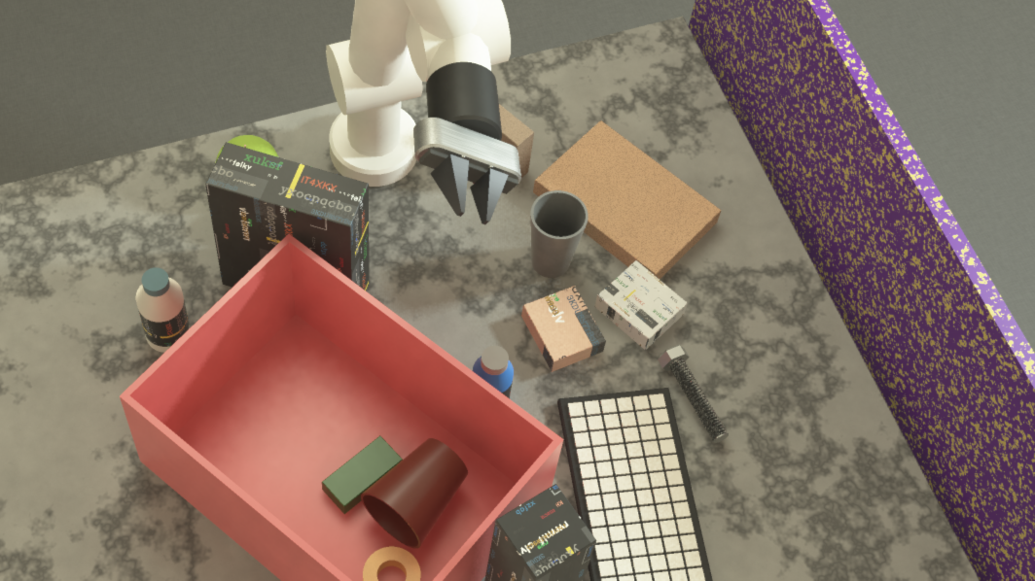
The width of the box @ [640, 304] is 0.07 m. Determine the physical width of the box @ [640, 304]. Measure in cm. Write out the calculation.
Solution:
True size: about 7.0 cm, as given
So the width is 7.0 cm.
